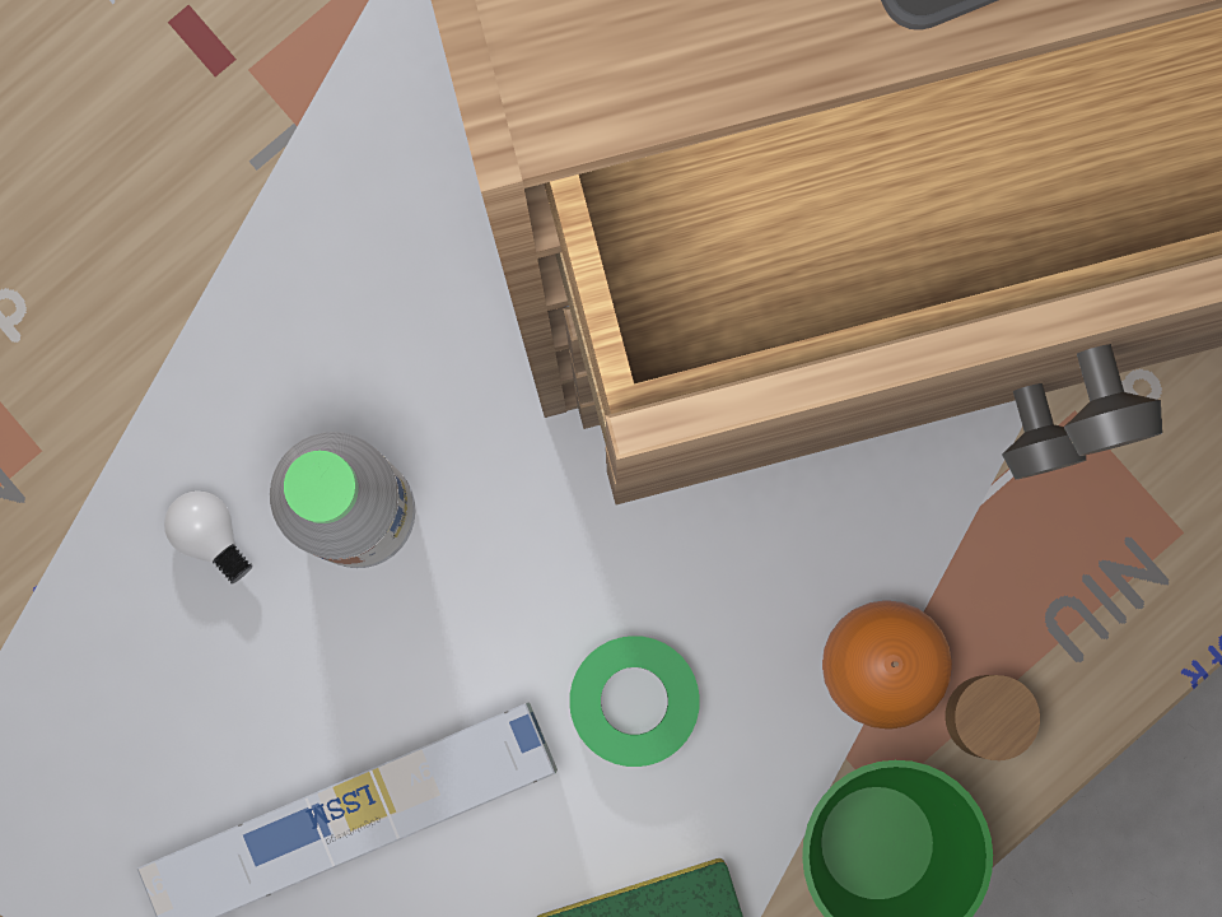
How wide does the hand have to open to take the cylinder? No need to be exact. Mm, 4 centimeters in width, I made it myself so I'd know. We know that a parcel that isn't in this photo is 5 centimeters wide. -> 4 centimeters
